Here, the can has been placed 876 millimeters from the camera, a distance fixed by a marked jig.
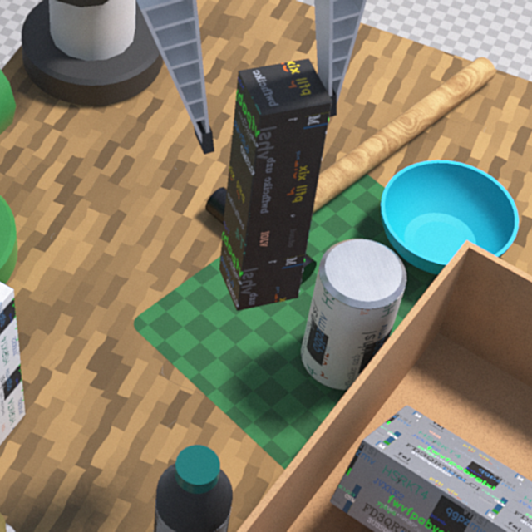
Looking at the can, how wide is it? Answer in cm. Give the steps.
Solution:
Depth = 87.6 cm (given)
Opposite edges: (311, 305), (393, 323)
Apparent size = √((393 - 311)² + (323 - 305)²) = 84 px
Focal length ≈ 1320 px
True size = depth · apparent size / focal length = 87.6 · 84 / 1320 = 5.6 cm
